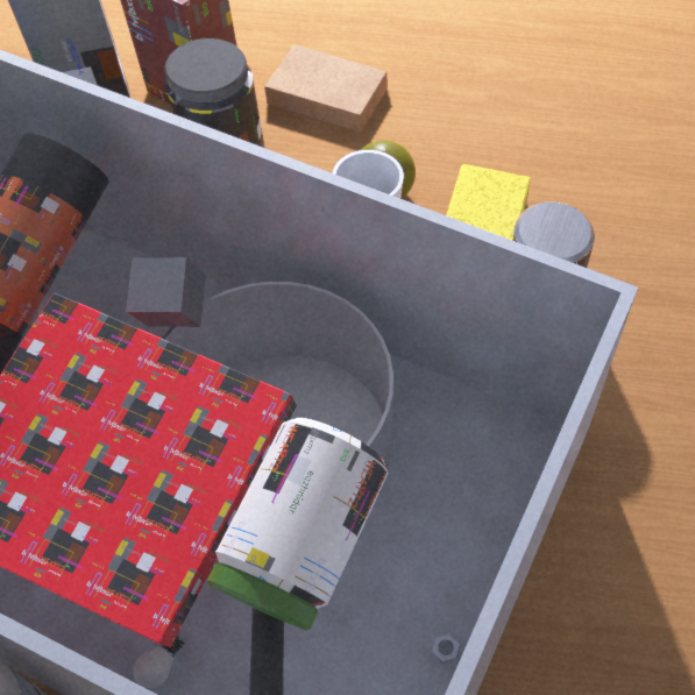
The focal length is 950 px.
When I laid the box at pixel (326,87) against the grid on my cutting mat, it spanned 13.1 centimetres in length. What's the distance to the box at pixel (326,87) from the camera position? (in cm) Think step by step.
Actual size: about 13.1 cm, as given
Edge pixels: (275, 72), (377, 102)
Size in the image = sqrt((377 - 275)^2 + (102 - 72)^2) = 106 px
Distance from the camera = focal length * actual size / size in the image = 950 * 13.1 / 106 = 117.4 cm
